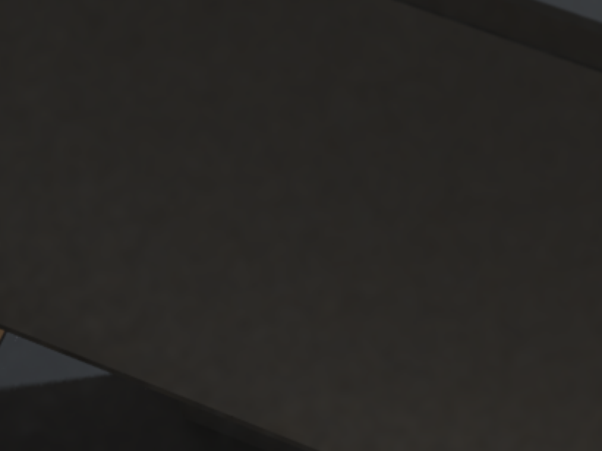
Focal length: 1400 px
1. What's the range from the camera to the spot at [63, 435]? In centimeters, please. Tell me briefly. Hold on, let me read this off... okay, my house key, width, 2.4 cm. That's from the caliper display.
Close to 55.3 cm.
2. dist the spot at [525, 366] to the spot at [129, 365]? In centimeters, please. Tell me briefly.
approx 18.8 cm
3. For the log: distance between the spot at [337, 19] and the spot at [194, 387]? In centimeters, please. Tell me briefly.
Looks like 26.8 cm.
